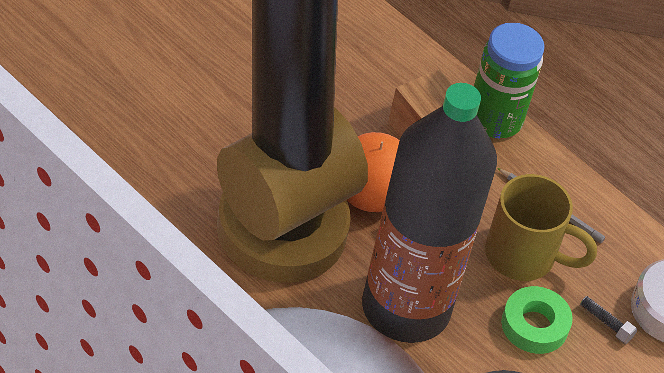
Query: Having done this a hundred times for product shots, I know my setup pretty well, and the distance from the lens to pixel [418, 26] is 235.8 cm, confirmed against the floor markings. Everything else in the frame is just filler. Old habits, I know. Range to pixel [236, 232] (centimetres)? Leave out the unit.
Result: 141.3
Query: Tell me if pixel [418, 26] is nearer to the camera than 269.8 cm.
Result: Yes.
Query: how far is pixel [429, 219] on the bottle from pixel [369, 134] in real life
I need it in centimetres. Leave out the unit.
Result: 17.8
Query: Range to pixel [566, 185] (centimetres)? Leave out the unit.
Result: 151.4
